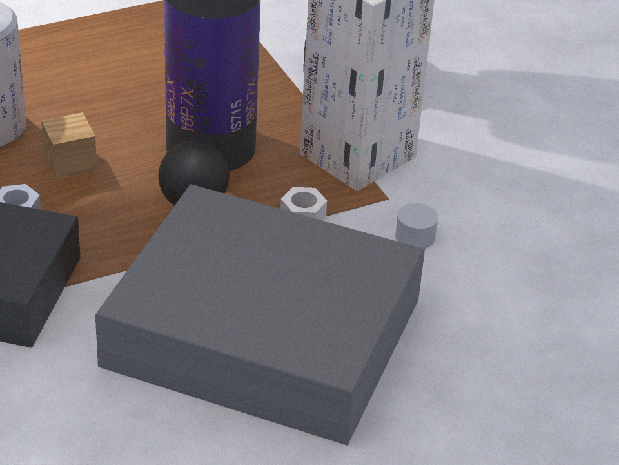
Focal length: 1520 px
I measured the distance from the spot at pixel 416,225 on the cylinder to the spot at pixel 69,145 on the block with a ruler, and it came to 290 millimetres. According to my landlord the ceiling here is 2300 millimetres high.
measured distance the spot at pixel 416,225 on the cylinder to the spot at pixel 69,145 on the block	290 millimetres.
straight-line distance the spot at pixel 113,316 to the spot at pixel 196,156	190 millimetres.
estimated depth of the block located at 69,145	1232 millimetres.
